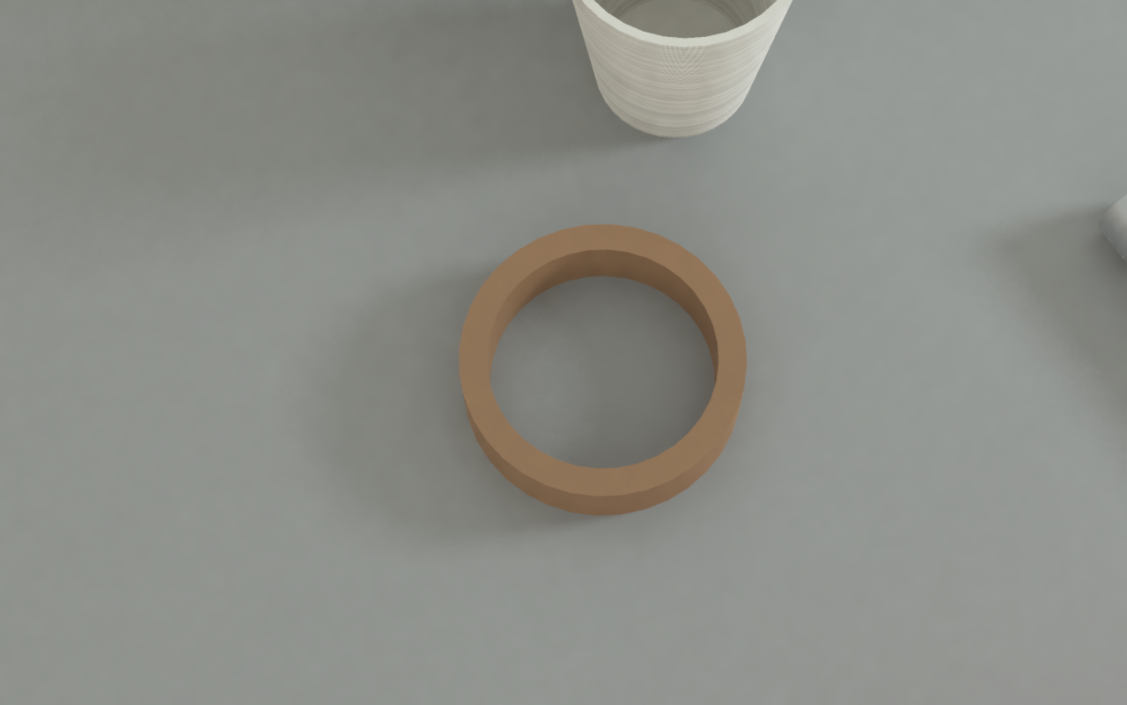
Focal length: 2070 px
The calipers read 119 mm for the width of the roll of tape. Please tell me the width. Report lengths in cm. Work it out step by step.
Actual size = 11.9 cm (given)
Answer: 11.9 cm
